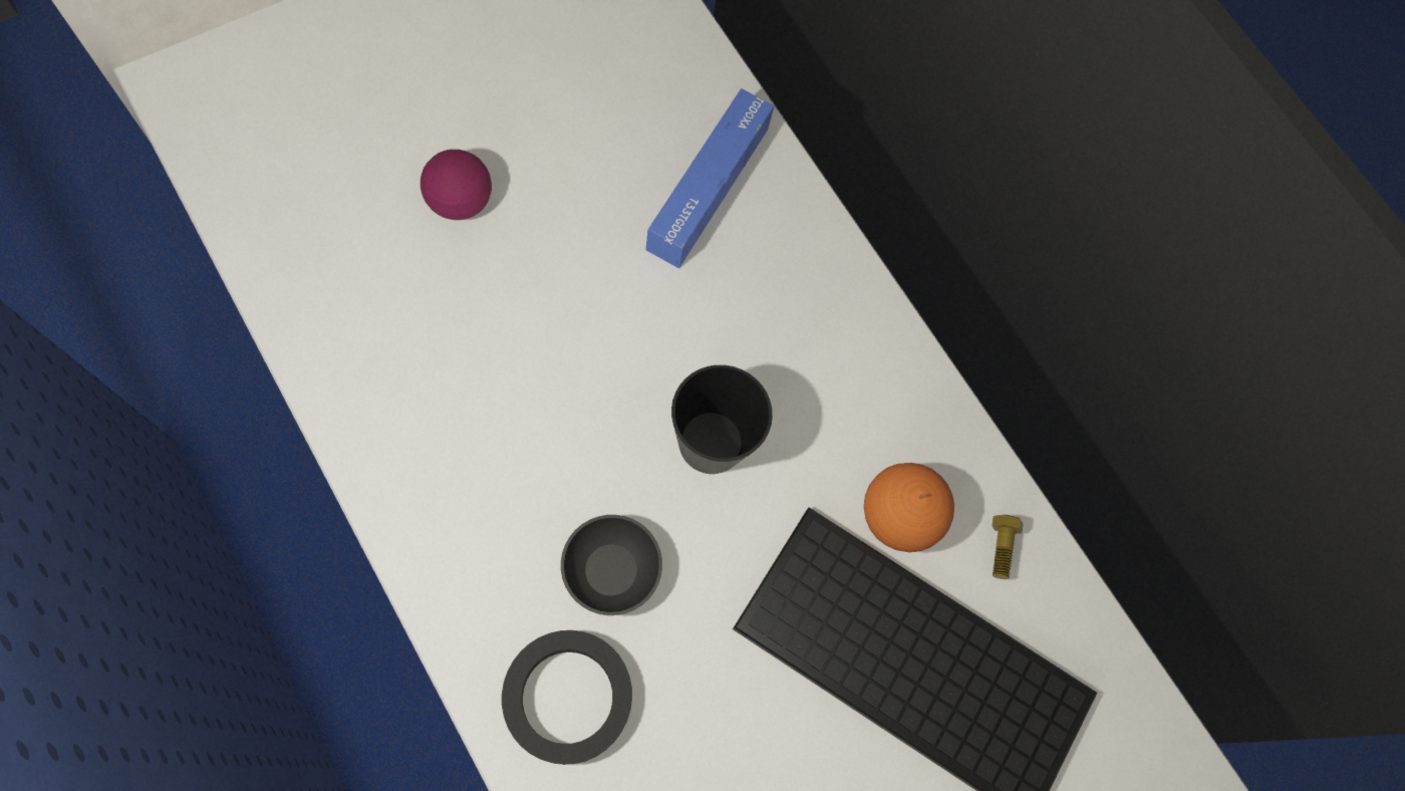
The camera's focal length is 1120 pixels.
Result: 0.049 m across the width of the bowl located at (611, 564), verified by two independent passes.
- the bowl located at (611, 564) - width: 0.049 m
